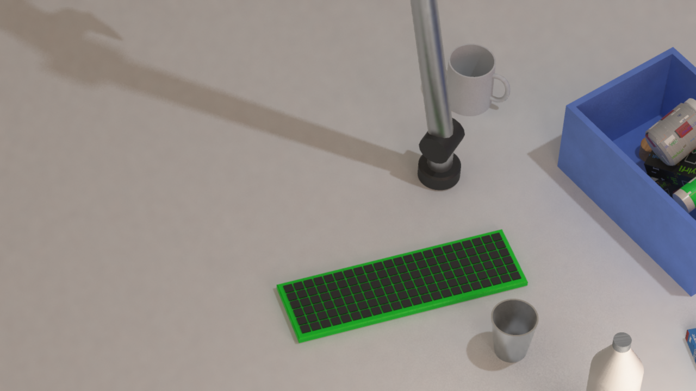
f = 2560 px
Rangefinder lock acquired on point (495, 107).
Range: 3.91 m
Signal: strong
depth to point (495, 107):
3.91 m.
